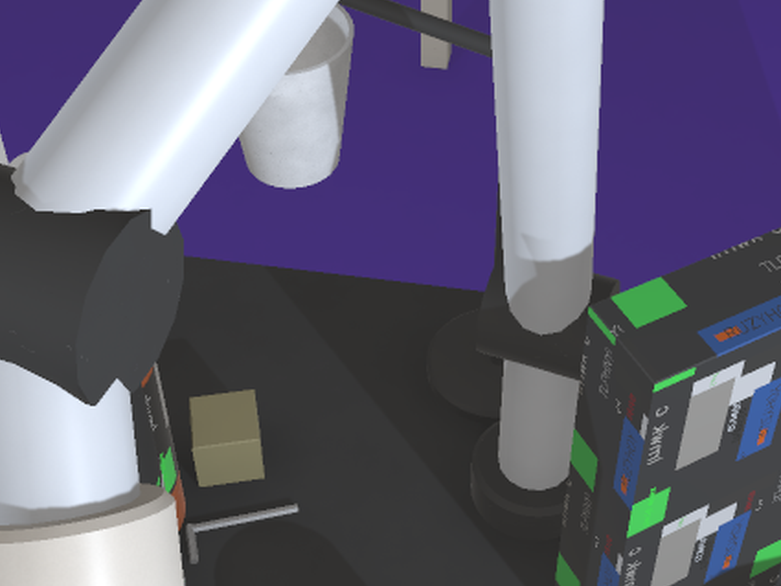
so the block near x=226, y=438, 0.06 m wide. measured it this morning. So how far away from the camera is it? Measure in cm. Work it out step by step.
Physical size ≈ 6.0 cm (as stated)
Edge pixels: (191, 442), (260, 434)
Size in the image = sqrt((260 - 191)^2 + (442 - 434)^2) = 69 px
Focal length ≈ 1390 px
Distance from the camera = focal length * physical size / size in the image = 1390 * 6.0 / 69 = 120.9 cm
